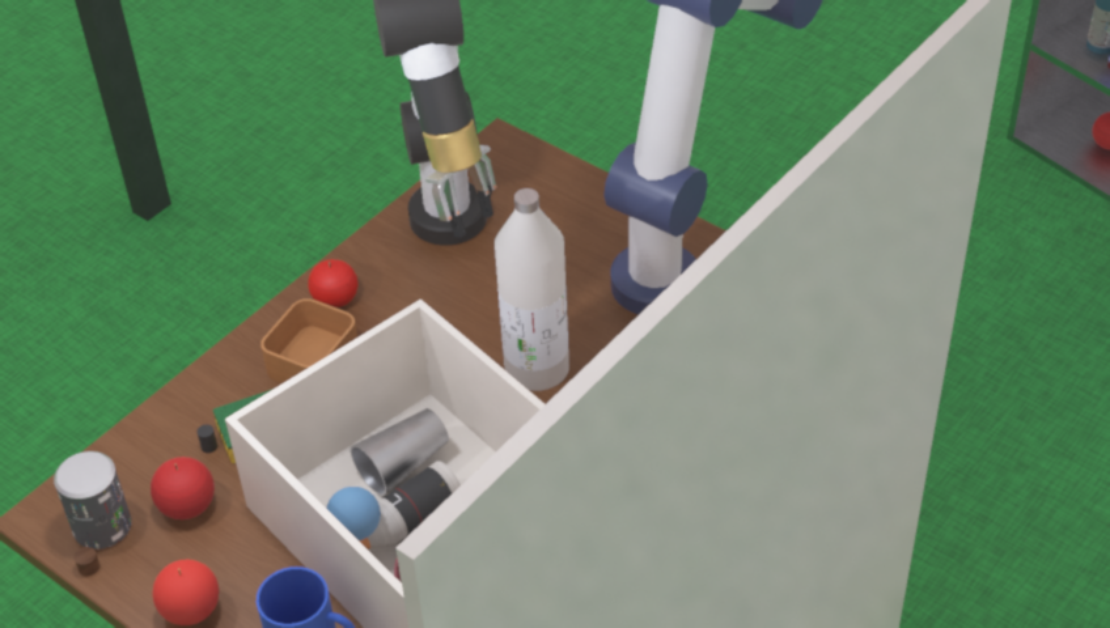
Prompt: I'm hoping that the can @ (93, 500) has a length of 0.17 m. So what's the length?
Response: Roughly 0.12 m at its longest.

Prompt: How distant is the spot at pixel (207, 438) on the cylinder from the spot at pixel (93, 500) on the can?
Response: Around 0.2 m, point to point.

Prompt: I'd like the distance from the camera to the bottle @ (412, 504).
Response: Looks like 2.22 m.

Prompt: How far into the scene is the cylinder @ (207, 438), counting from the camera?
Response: Roughly 2.34 m.

